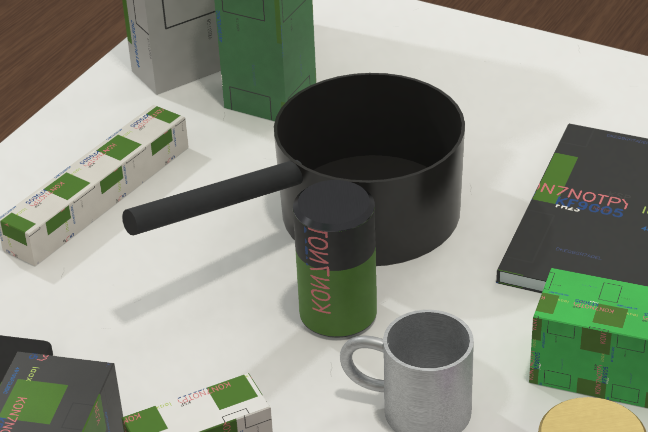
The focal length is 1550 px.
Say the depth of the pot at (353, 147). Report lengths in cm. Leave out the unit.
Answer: 149
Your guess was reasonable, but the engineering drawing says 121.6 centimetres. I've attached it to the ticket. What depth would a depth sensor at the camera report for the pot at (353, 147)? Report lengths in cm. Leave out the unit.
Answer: 121.6
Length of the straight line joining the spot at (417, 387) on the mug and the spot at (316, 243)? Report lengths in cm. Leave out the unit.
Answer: 12.1
